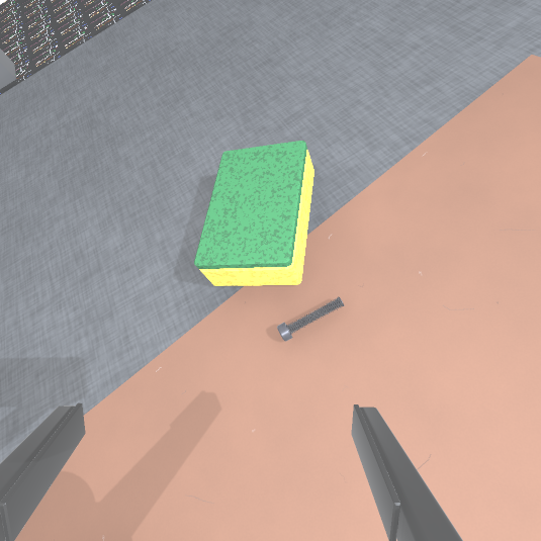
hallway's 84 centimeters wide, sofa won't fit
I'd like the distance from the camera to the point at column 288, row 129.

29.1 centimeters.

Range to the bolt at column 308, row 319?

Approximately 20.4 centimeters.

